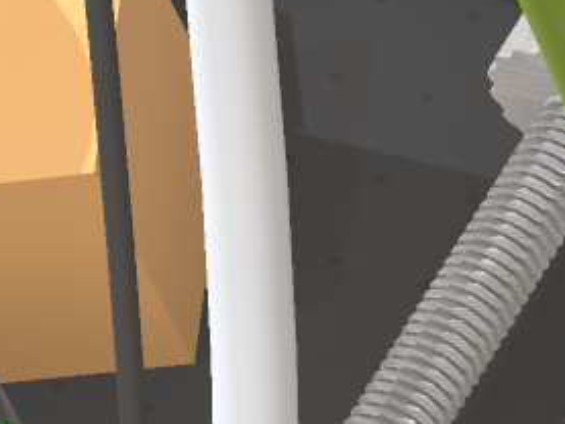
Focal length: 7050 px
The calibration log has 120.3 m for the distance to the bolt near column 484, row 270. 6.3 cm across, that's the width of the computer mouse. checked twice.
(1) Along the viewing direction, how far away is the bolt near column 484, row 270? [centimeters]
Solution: I think there's been a mix-up: it looks like 120.3 cm, not 120.3 m.
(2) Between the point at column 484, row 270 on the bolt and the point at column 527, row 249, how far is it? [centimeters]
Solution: About 0.9 cm
